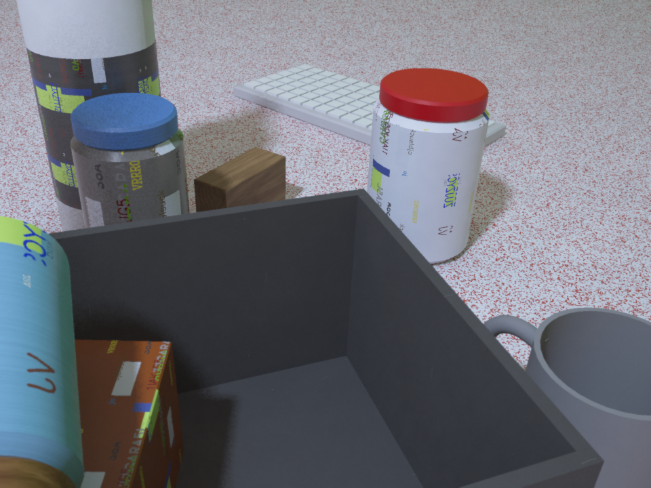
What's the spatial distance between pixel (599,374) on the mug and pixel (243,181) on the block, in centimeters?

29.7 centimetres.

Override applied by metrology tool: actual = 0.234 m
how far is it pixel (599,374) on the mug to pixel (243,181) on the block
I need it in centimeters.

23.4 centimetres.

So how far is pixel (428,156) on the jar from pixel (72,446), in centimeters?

25.8 centimetres.

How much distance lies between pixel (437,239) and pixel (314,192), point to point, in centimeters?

12.2 centimetres.

